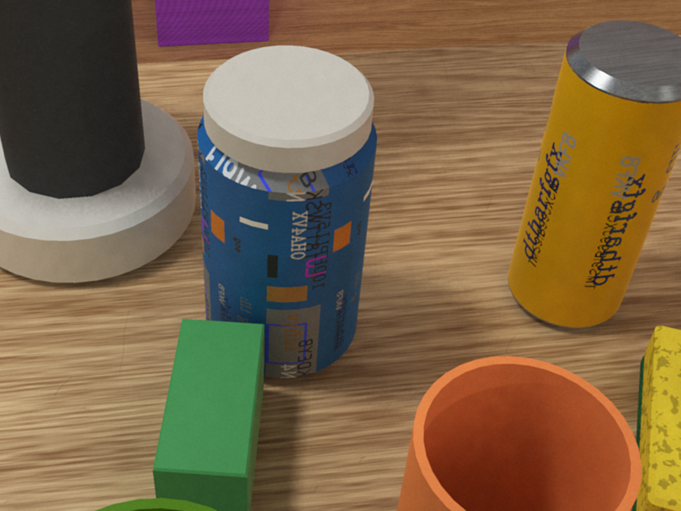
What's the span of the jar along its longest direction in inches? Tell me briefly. Maybe 5.4 in.
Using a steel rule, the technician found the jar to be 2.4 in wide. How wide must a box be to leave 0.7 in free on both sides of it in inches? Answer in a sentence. That comes to 3.8 in.
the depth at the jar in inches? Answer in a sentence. The depth is 12.9 in.
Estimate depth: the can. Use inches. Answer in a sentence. It's 14.3 in away.
